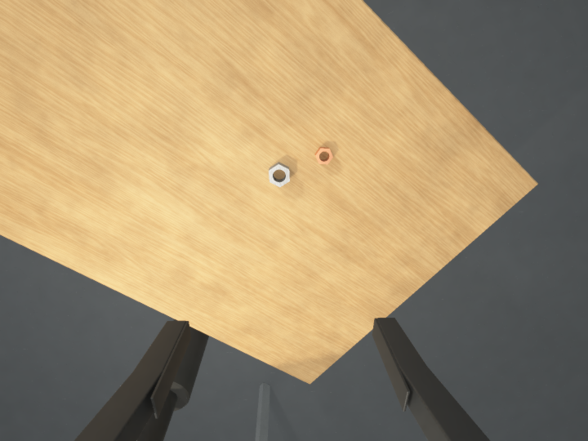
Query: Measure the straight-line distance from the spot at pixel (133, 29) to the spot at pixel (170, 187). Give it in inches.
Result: 6.8 inches
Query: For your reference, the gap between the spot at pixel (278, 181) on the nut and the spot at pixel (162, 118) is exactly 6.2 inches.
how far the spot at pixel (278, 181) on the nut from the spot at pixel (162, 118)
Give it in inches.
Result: 6.2 inches
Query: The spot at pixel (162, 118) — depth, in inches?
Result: 13.1 inches
